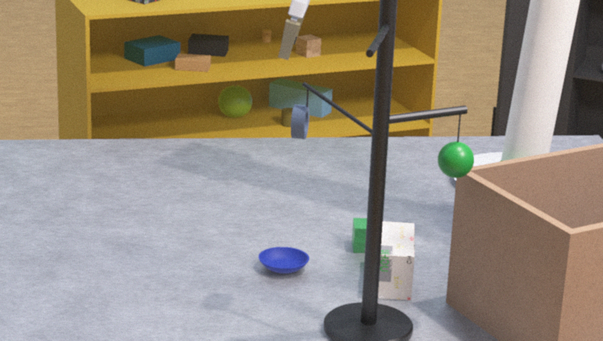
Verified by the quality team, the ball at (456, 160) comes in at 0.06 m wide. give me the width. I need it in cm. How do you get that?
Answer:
True span: about 6.0 cm, as given
Answer: 6.0 cm
